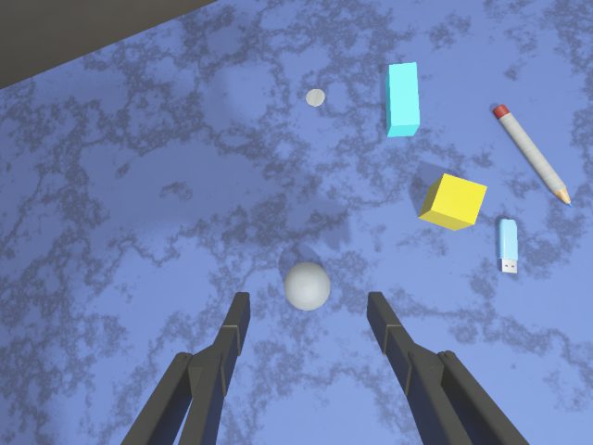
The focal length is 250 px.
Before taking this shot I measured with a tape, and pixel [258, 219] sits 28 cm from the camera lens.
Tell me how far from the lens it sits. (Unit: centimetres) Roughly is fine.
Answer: 28 cm
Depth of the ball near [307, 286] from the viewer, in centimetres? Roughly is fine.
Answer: Roughly 21 cm
